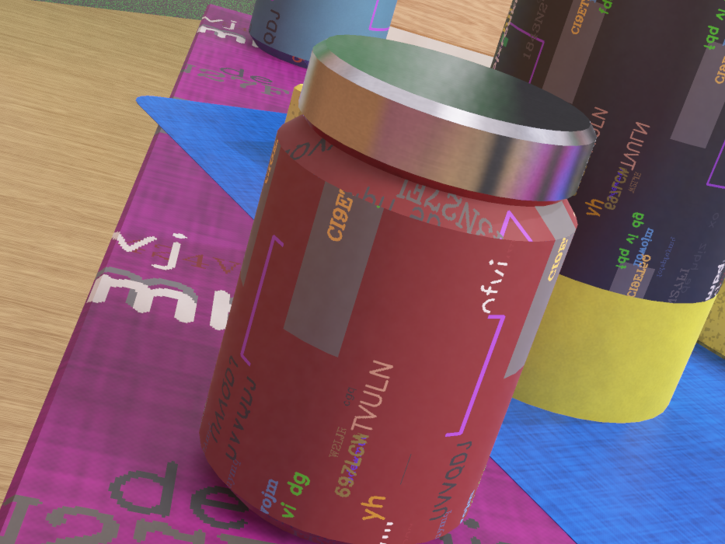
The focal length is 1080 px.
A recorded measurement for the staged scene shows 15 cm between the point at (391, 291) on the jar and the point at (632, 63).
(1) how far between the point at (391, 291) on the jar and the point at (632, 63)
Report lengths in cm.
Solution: 15 cm
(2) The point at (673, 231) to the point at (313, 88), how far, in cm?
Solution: About 16.6 cm
